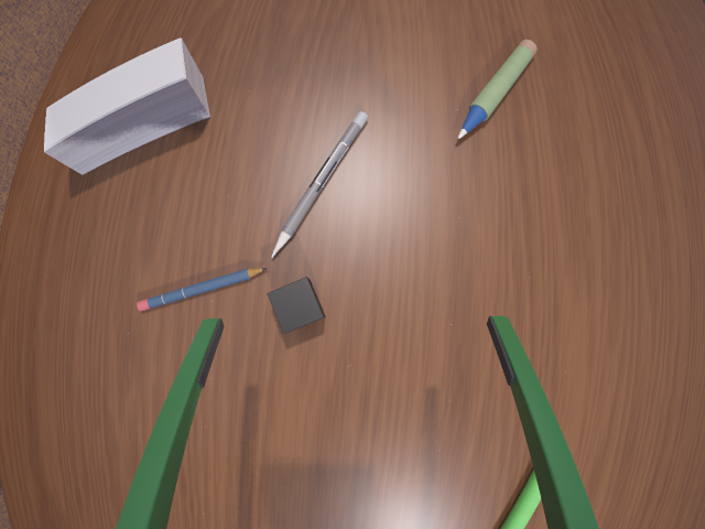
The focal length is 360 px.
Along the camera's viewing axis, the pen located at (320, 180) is 9.2 inches out.
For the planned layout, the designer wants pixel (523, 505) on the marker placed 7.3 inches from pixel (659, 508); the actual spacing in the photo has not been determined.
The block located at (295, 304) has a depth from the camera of 8.1 inches.
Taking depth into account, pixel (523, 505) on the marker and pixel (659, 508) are 7.9 inches apart.
